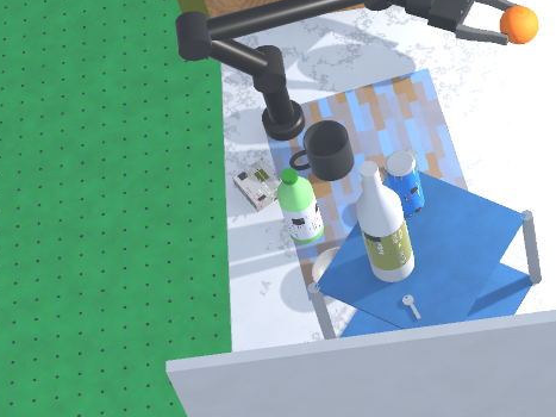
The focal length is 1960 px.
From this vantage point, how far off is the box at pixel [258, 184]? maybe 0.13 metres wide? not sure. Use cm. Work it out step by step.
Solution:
Real size ≈ 7.3 cm
Edges: (245, 195), (273, 171)
Size in the image = sqrt((273 - 245)^2 + (195 - 171)^2) = 37 px
Distance = focal length * real size / size in the image = 1960 * 7.3 / 37 = 386.7 cm
